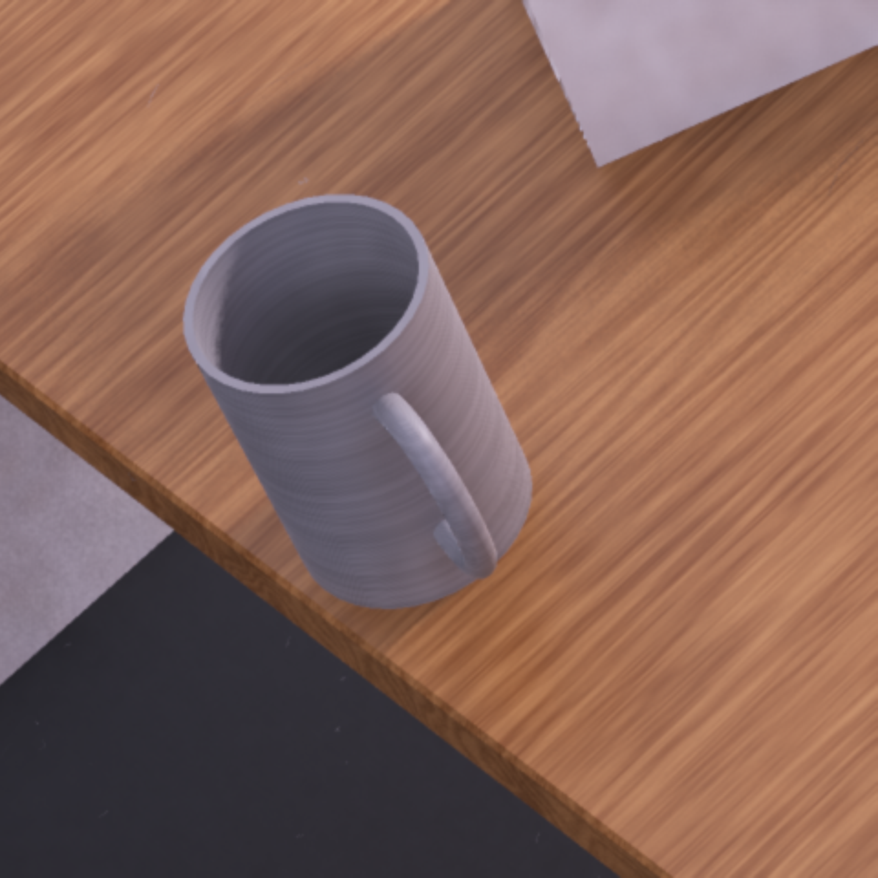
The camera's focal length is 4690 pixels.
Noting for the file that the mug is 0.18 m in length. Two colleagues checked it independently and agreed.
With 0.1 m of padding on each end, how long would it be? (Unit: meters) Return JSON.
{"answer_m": 0.38}
